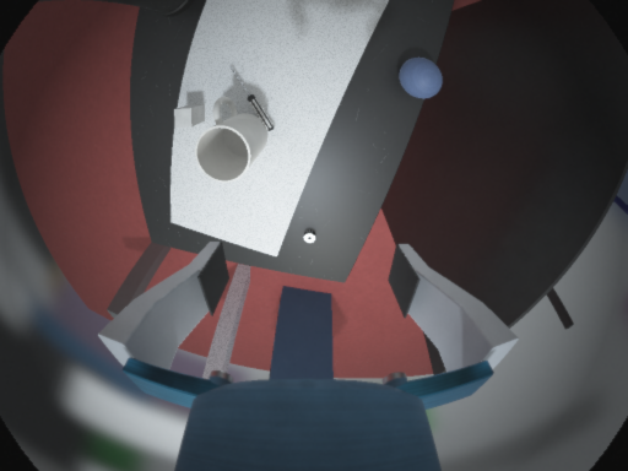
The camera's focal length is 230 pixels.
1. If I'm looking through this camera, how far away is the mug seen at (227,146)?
36.2 cm.
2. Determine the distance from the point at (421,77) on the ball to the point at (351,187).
23.4 cm.
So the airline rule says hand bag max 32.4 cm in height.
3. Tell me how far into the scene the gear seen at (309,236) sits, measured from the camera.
47.1 cm.
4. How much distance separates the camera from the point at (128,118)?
107.4 cm.
